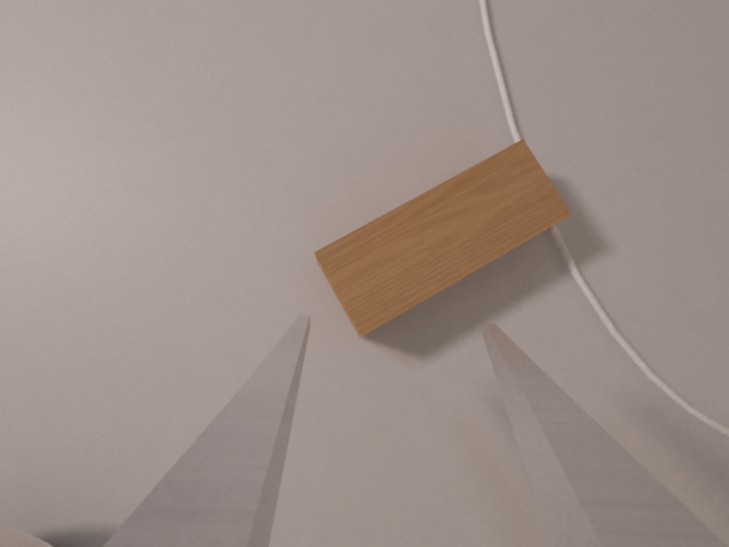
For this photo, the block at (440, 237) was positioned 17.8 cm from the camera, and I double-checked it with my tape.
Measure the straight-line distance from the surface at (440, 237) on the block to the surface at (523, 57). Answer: about 11.7 cm
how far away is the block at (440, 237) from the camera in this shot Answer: 17.8 cm
